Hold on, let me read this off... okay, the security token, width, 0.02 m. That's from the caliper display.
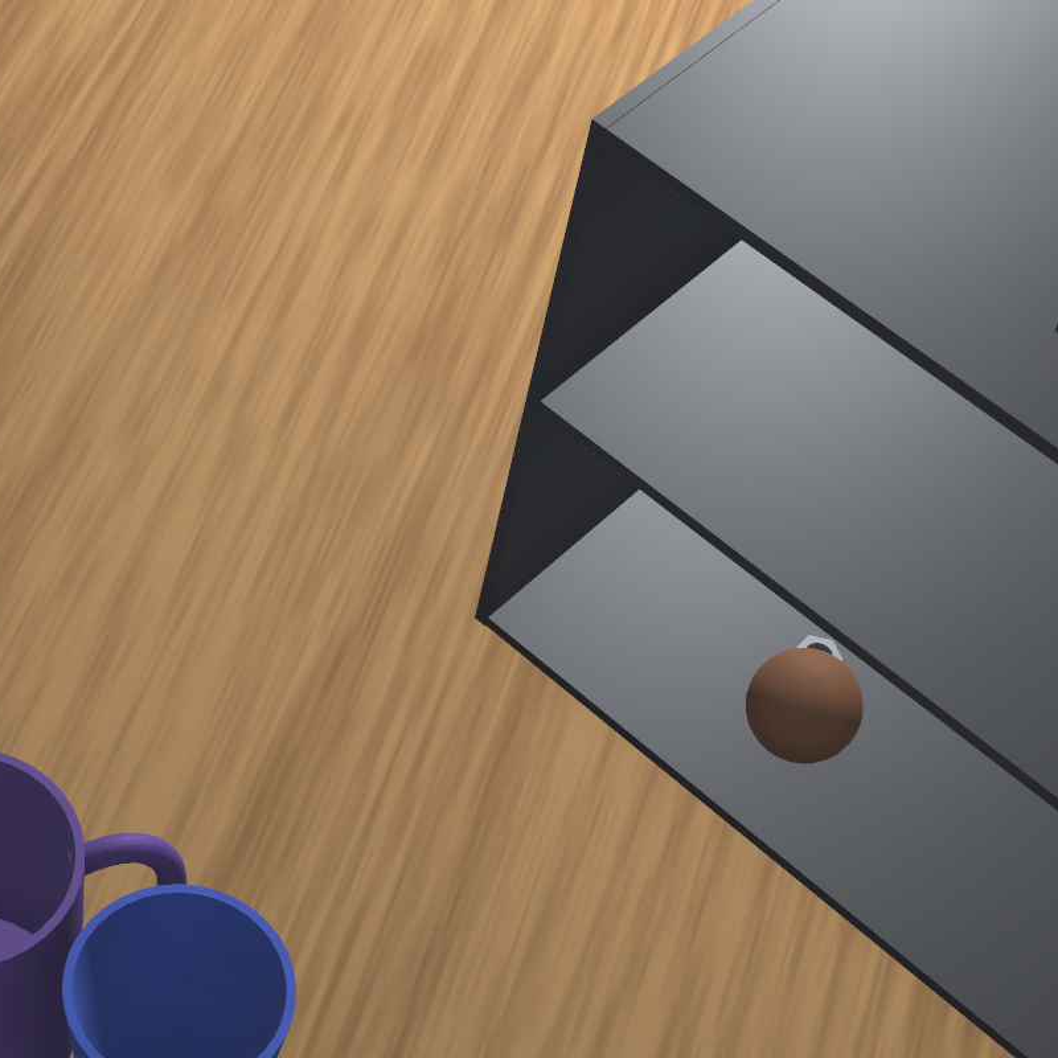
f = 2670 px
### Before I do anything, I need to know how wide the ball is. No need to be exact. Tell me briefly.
roughly 0.04 m

